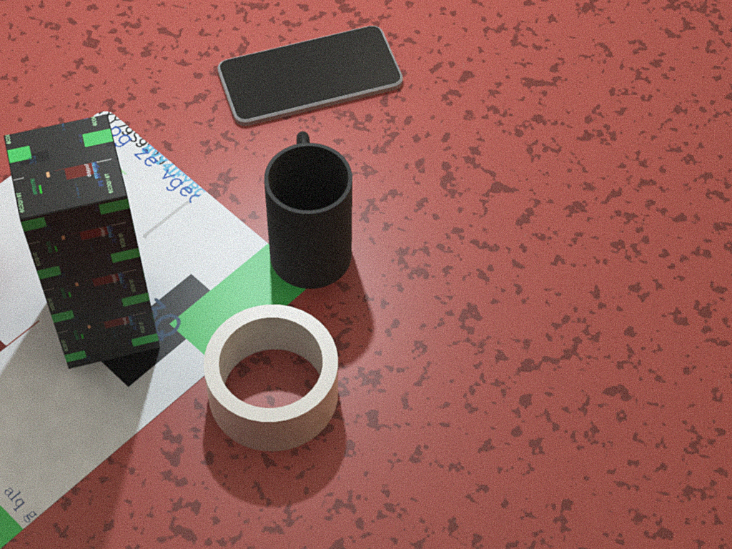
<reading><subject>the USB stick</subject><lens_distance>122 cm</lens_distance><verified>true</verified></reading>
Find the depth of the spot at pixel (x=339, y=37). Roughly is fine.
128 cm
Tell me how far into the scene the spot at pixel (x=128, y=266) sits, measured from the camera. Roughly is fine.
101 cm
